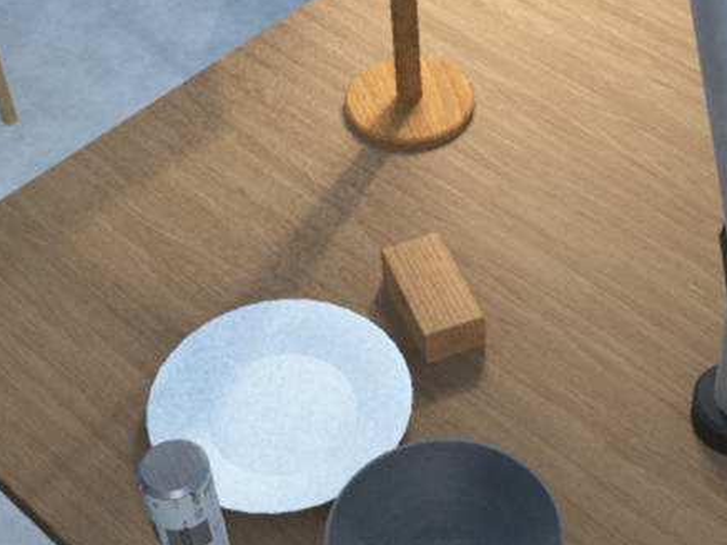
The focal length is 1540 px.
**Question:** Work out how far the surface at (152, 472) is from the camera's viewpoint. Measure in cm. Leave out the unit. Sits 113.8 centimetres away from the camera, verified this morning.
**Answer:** 113.8

